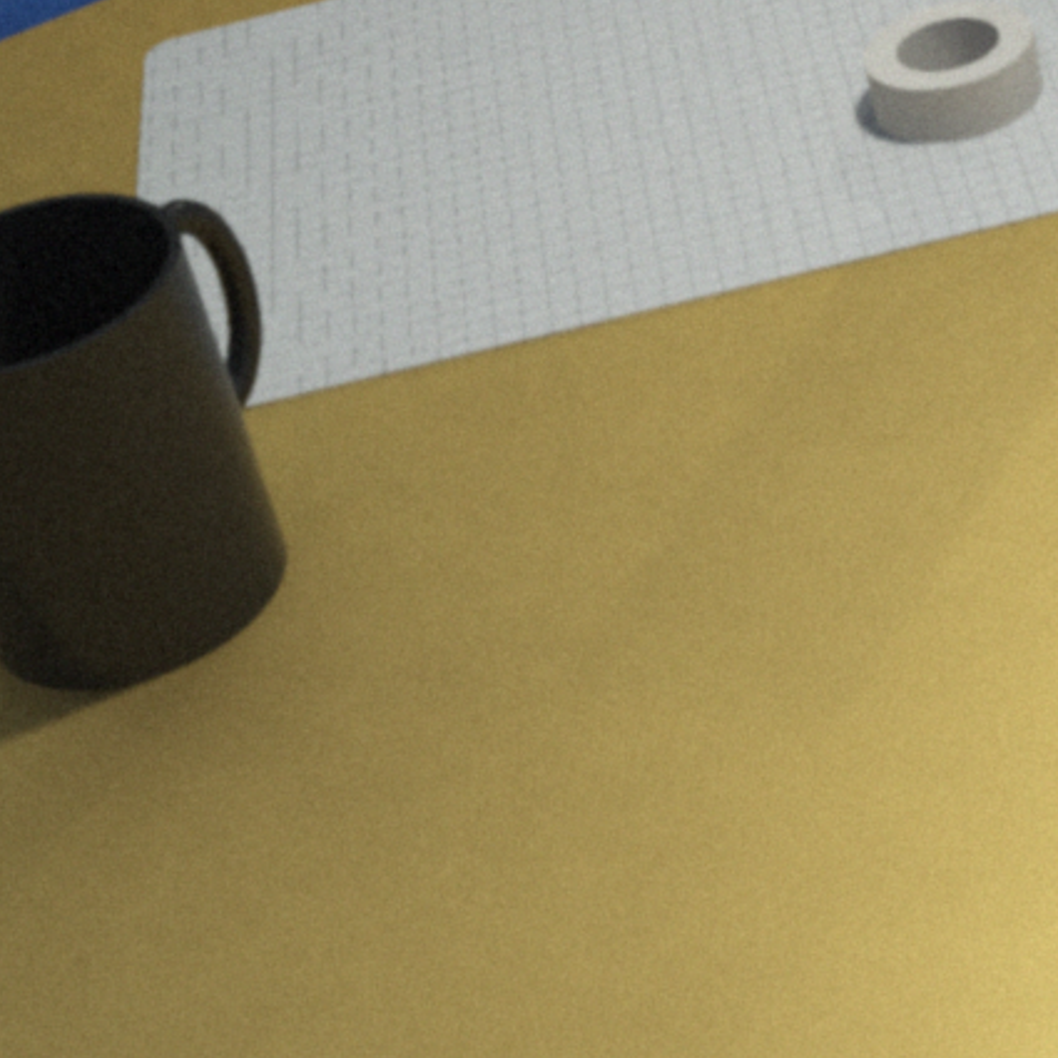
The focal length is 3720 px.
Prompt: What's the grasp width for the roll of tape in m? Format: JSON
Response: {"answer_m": 0.051}

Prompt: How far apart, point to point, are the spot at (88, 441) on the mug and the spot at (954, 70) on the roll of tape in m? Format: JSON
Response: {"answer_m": 0.311}

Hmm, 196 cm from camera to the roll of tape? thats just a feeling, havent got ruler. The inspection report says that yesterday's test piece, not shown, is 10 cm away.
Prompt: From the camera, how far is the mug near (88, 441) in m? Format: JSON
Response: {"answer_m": 0.959}

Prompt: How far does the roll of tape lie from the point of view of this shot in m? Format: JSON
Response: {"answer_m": 1.118}

